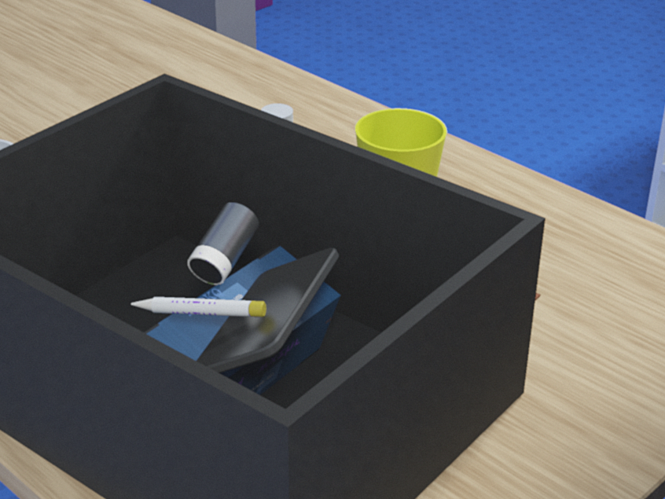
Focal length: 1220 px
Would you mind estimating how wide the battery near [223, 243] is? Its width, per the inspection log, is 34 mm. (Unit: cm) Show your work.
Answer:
Physical size = 3.4 cm (your figure)
Answer: 3.4 cm
